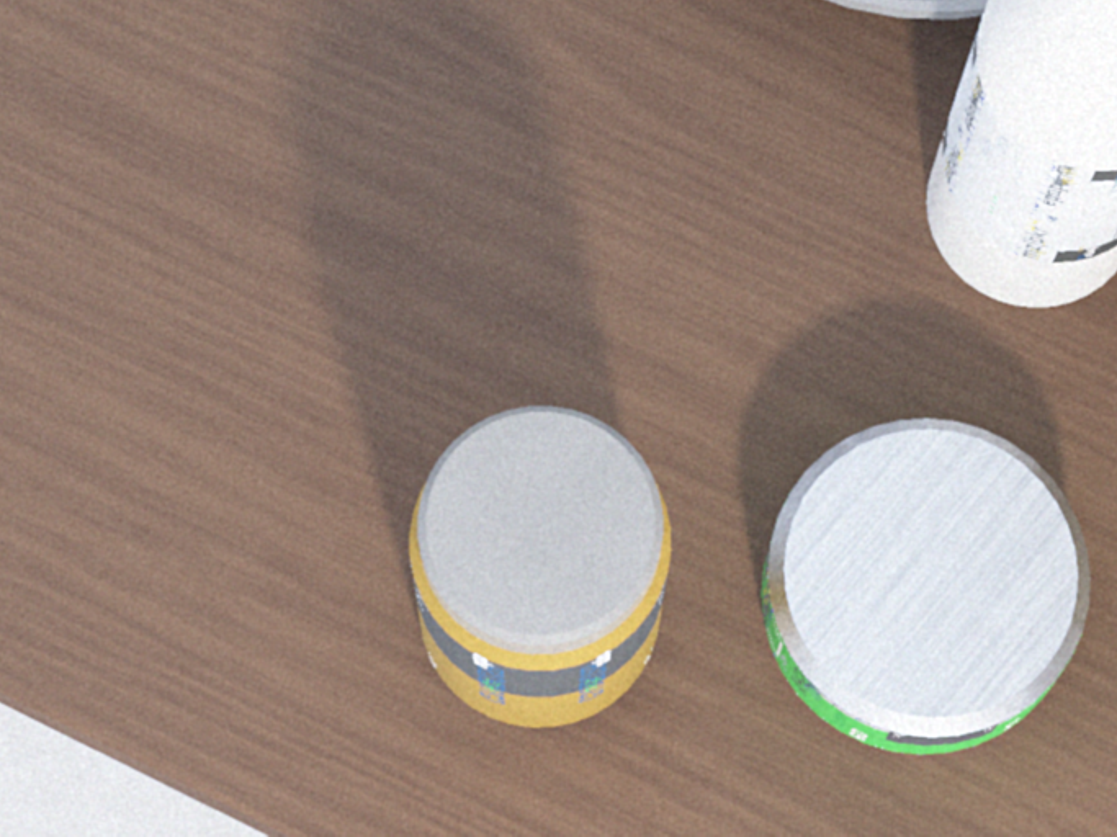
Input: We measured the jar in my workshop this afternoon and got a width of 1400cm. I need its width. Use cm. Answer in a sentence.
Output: About 6.2cm, going by the photo. Is 1400cm a typo?
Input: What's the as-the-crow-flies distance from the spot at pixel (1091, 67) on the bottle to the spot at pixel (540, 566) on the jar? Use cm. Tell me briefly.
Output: Just about 17.7cm.
